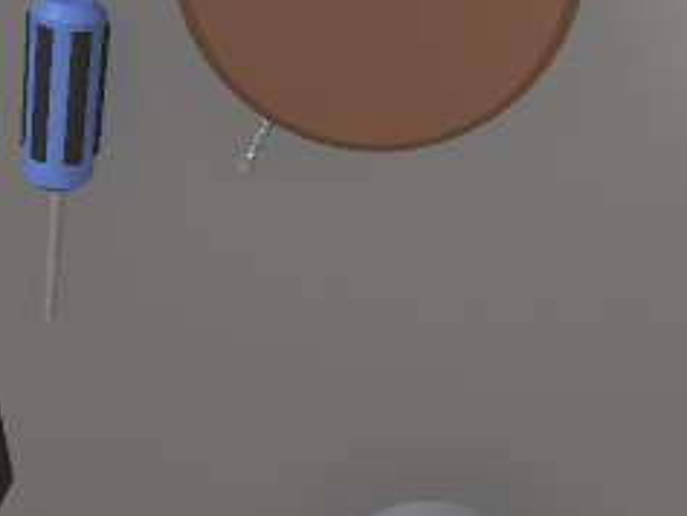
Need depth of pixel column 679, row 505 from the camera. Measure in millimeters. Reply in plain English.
Pixel column 679, row 505 has a depth from the camera of 304 mm.
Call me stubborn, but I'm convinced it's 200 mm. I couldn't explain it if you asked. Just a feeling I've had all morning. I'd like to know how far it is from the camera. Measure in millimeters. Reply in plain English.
The z-distance from the camera to pixel column 679, row 505 is 304 mm.
